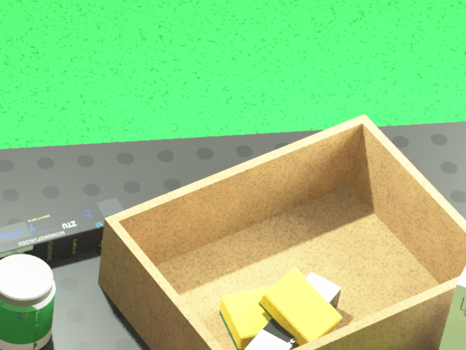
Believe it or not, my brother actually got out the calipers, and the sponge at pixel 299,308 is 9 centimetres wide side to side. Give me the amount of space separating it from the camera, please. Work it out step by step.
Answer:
Real size = 9.0 cm, as given
Endpoints: (275, 284), (323, 335)
Size in the image = √((323 − 275)² + (335 − 284)²) = 70 px
Focal length ≈ 2370 px
Distance = focal length × real size / size in the image = 2370 × 9.0 / 70 = 304.7 cm
